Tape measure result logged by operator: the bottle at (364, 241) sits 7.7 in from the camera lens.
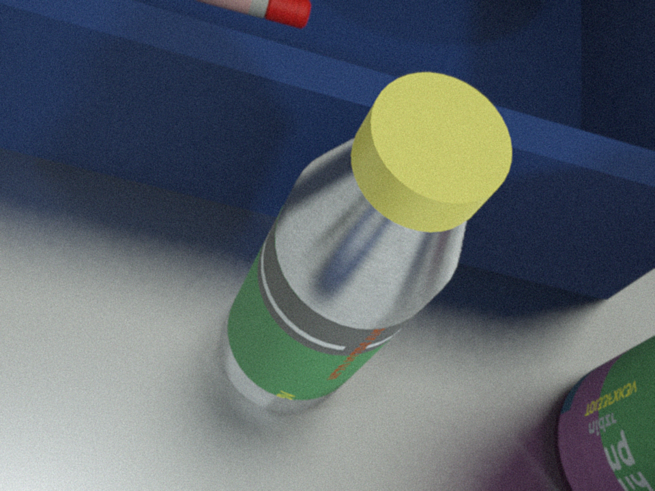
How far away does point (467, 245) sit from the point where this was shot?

~12.6 in

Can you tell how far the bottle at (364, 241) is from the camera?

7.7 in

